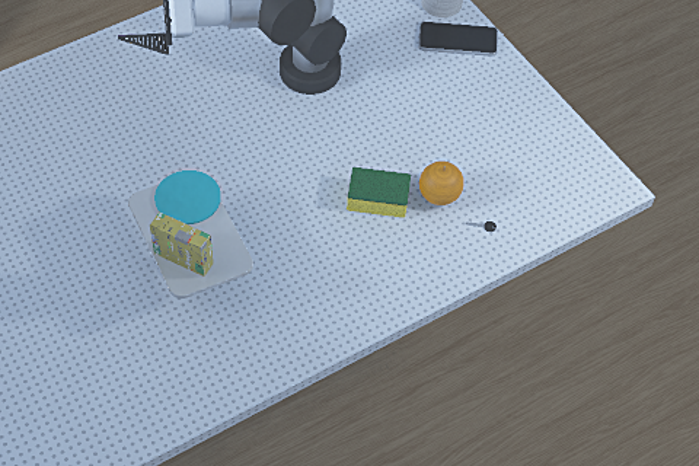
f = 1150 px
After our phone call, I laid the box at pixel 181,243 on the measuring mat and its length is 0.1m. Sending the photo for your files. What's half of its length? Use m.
That comes to 0.05m.
